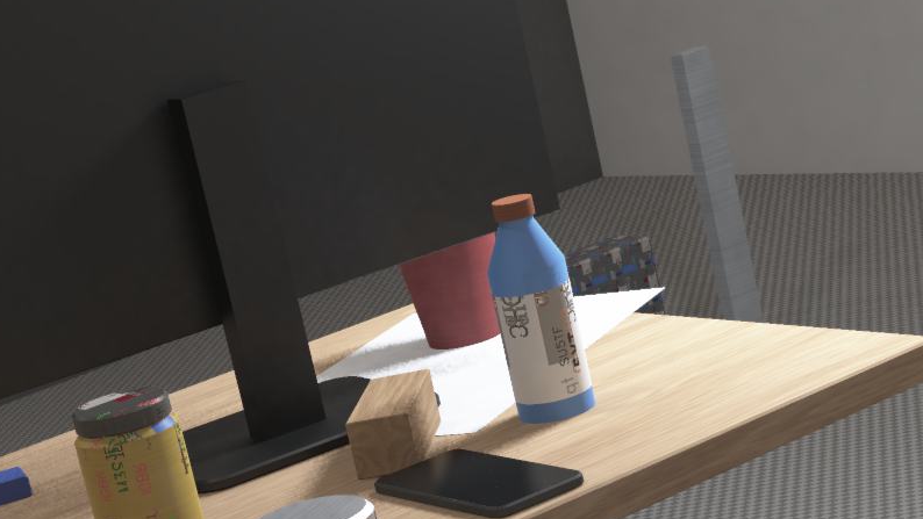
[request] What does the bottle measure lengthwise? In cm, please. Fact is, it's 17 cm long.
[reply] The overall length of the bottle works out to 17 cm.
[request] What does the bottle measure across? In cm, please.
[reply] The true width of the bottle is 6 cm.
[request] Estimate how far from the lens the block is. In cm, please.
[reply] The camera is separated from the block by 193 cm.
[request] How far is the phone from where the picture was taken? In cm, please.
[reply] Measured from the camera, the phone is 184 cm away.
